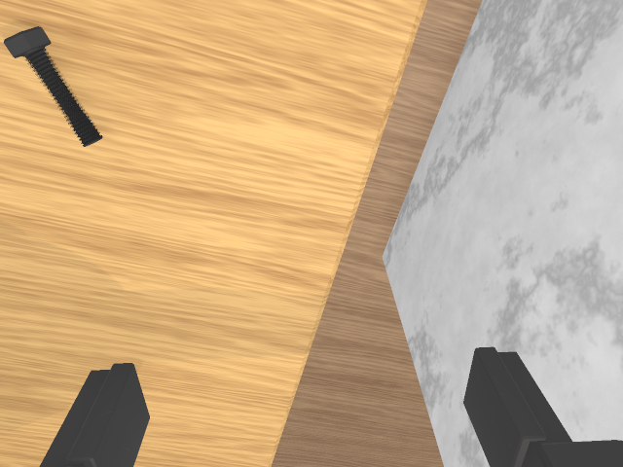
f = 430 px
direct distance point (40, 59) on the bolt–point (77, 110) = 14 mm.
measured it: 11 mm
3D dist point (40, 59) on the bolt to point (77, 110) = 11 mm.
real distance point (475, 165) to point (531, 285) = 227 mm.
